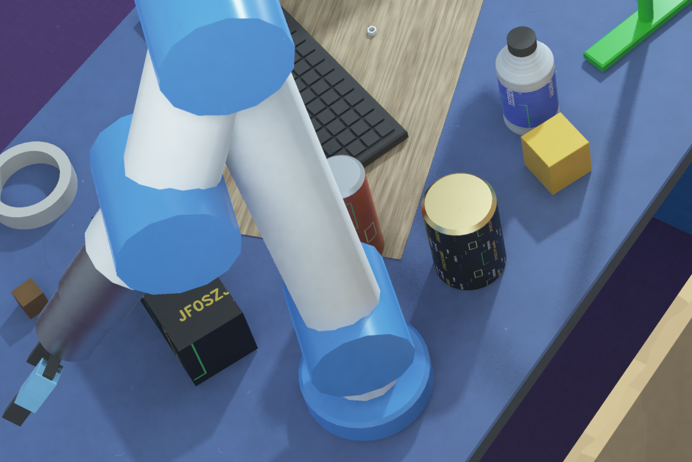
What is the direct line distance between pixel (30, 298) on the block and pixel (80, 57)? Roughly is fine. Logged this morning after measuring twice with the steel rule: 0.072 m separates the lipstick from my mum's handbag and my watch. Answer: Approximately 1.4 m
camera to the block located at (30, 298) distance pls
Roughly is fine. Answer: Approximately 1.8 m
